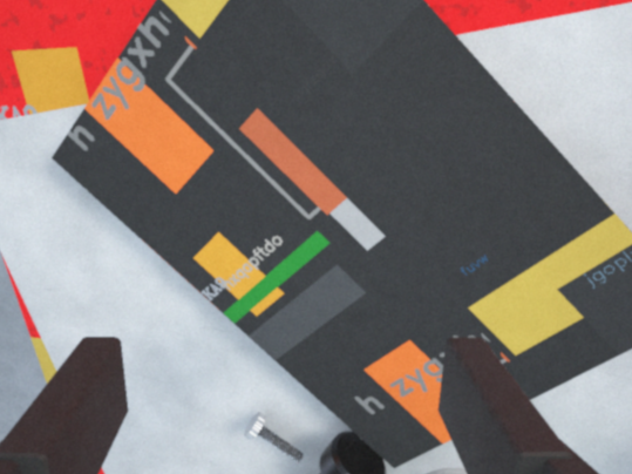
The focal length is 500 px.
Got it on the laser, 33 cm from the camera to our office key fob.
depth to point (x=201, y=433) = 29 cm
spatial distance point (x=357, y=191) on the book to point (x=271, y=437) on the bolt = 15 cm
